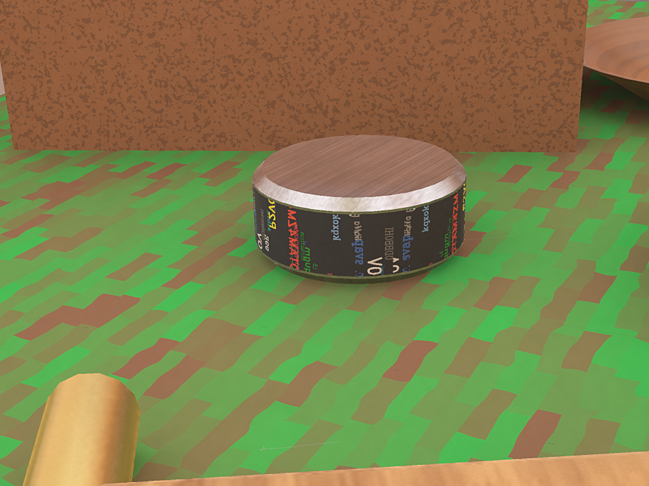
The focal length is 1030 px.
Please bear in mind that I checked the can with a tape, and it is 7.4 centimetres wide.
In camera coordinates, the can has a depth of 34 centimetres.
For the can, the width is 7.4 centimetres.
